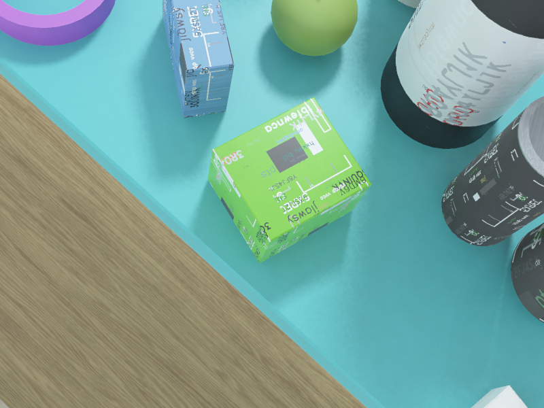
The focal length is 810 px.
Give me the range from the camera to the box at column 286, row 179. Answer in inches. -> That's 19.1 inches.
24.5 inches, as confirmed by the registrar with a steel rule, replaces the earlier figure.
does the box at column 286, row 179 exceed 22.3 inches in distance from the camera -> yep
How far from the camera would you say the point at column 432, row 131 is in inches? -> That's 27.5 inches.
